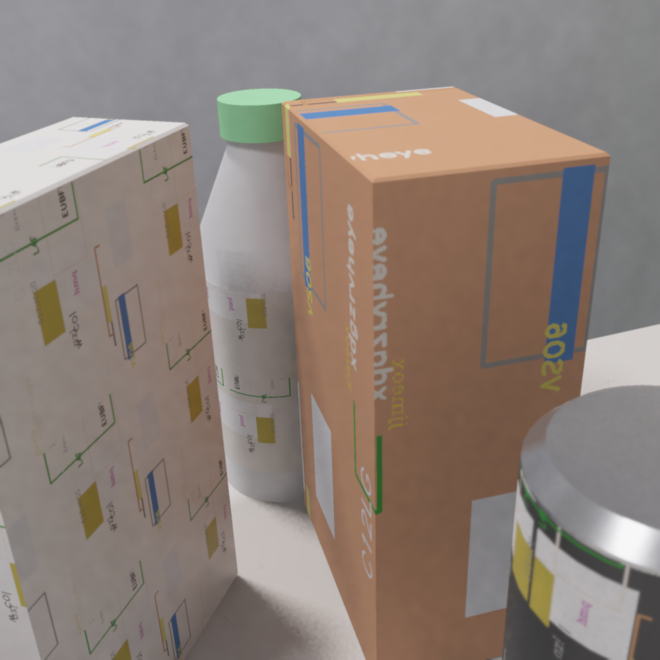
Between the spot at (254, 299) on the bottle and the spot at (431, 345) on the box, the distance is 11 centimeters.
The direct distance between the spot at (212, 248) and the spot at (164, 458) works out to 9 centimeters.
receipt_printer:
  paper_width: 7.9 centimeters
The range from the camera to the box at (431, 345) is 21 centimeters.
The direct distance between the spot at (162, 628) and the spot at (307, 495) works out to 9 centimeters.
